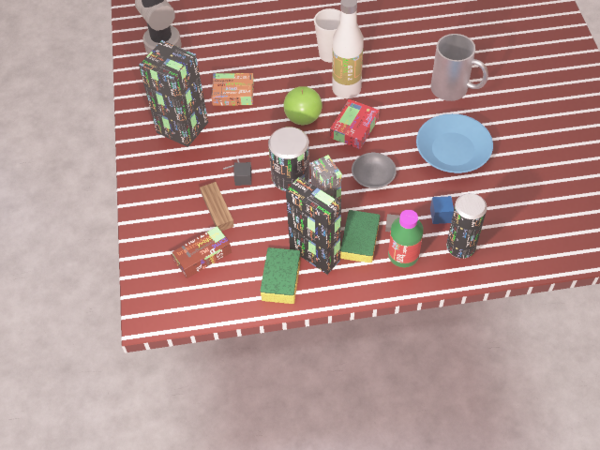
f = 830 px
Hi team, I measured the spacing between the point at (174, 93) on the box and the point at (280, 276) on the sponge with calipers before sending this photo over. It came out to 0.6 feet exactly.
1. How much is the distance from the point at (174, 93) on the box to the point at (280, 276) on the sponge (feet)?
0.6 feet
